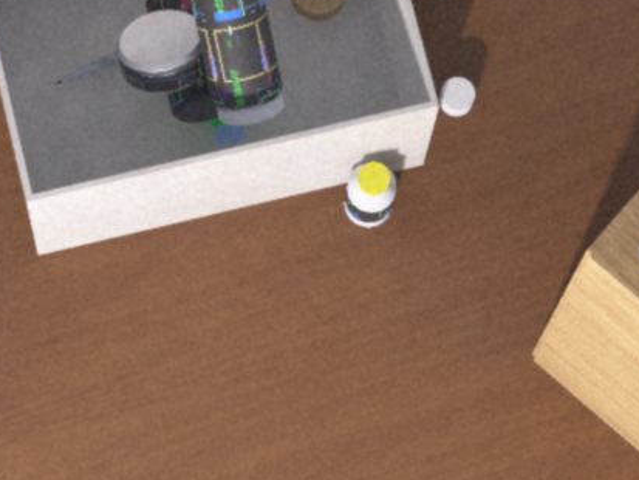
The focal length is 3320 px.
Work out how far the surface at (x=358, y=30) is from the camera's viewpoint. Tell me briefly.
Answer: I'd say 3.24 meters.
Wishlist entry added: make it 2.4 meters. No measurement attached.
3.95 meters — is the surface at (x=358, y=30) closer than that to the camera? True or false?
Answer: true
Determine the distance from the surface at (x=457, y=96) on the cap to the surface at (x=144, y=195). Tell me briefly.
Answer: Looks like 0.34 meters.
